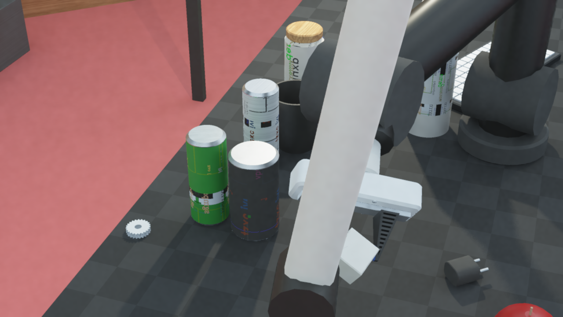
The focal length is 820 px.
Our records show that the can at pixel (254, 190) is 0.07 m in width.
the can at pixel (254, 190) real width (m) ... 0.07
